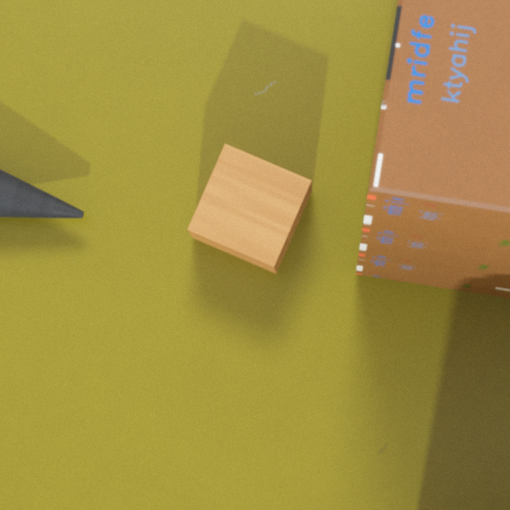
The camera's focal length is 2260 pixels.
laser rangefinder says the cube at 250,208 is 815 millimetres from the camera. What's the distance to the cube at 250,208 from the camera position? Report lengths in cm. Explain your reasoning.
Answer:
Distance = 81.5 cm (from the question)
Answer: 81.5 cm
